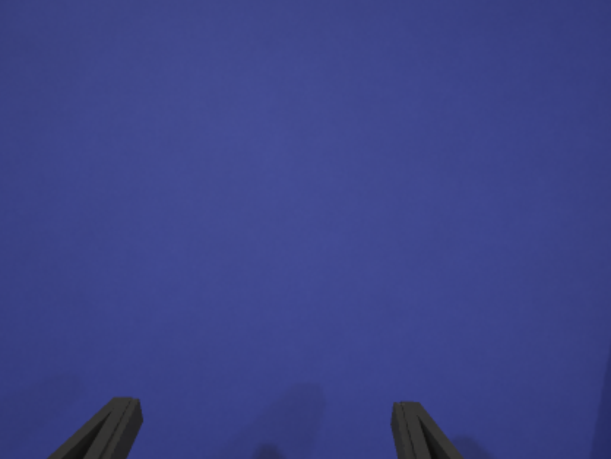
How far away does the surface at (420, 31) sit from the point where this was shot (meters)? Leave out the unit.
0.168
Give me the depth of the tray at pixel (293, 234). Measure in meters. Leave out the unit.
0.168
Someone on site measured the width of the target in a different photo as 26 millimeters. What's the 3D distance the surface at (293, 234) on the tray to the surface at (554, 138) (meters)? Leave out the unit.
0.097
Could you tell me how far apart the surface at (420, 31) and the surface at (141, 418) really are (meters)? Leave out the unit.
0.16
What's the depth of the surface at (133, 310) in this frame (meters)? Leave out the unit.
0.179
